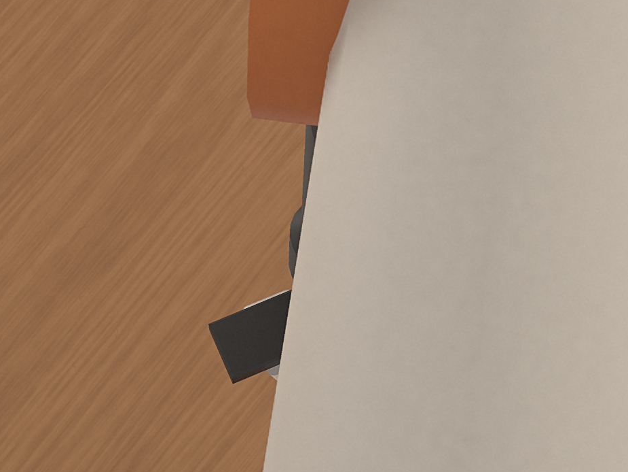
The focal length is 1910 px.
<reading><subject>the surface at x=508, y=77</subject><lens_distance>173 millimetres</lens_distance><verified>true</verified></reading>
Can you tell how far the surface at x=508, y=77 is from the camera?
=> 173 millimetres
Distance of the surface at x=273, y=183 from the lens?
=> 1340 millimetres
